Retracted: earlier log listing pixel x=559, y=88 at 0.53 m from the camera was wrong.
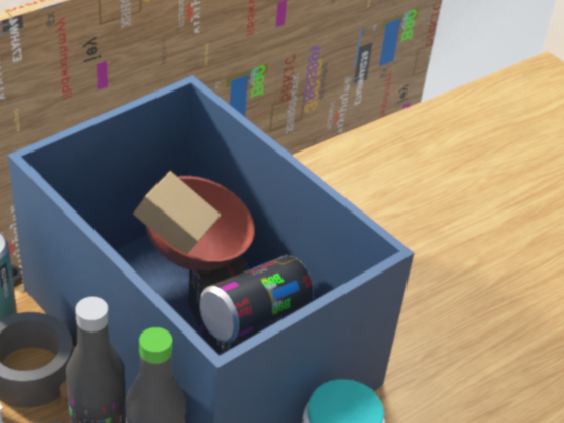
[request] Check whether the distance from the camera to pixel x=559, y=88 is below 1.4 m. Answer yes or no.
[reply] no
